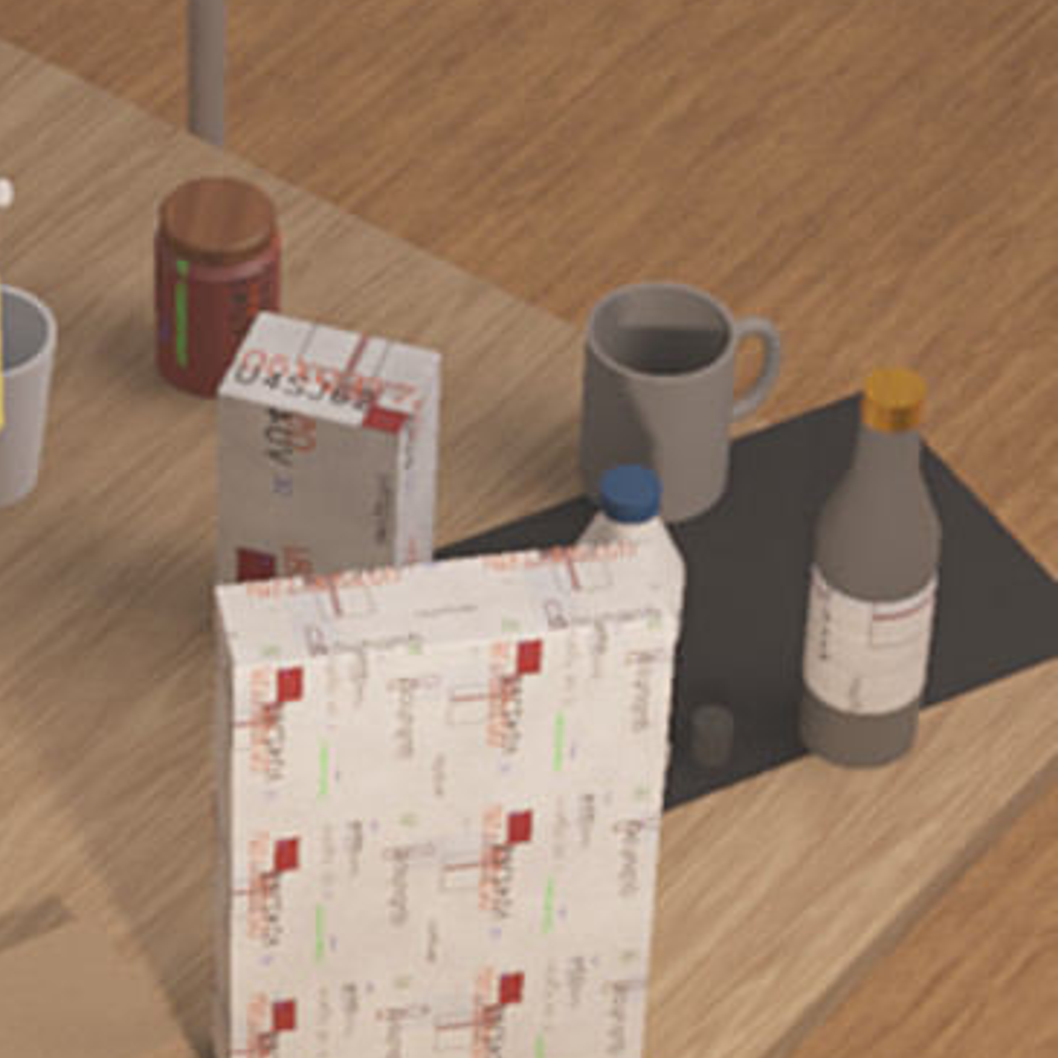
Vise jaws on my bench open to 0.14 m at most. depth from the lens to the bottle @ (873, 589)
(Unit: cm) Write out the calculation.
True span: about 5.8 cm
Edges: (817, 561), (935, 574)
Apparent span = sqrt((935 - 817)^2 + (574 - 561)^2) = 119 px
Focal length: about 5810 px
Depth = focal length * true span / apparent span = 5810 * 5.8 / 119 = 283.2 cm
